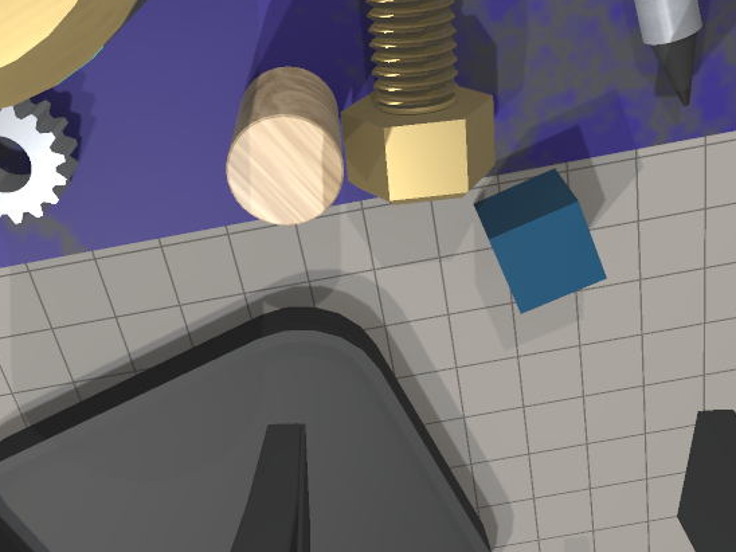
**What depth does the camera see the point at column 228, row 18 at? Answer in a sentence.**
The point at column 228, row 18 sits 212 millimeters from the camera.

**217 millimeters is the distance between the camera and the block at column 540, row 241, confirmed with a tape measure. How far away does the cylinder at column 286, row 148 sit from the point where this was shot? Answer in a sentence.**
The distance from the camera to the cylinder at column 286, row 148 is 183 millimeters.

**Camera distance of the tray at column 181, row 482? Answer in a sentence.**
The camera is separated from the tray at column 181, row 482 by 270 millimeters.

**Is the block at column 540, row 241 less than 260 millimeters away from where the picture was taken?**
Yep.

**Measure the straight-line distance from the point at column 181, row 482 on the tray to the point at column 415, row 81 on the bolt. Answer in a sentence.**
The straight-line distance between the point at column 181, row 482 on the tray and the point at column 415, row 81 on the bolt is 146 millimeters.

